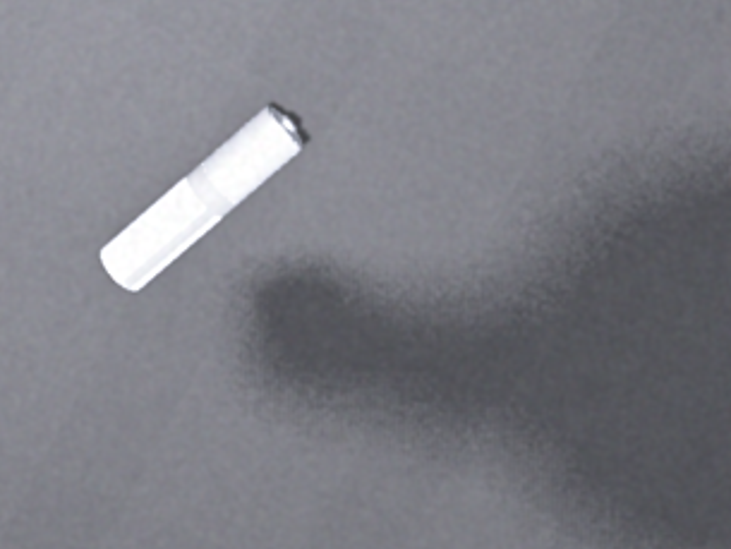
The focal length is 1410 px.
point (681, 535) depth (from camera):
31.2 cm
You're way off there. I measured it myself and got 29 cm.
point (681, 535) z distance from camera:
29 cm
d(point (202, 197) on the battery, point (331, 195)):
2.5 cm
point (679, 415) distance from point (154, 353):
10.3 cm
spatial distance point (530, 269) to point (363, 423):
4.5 cm
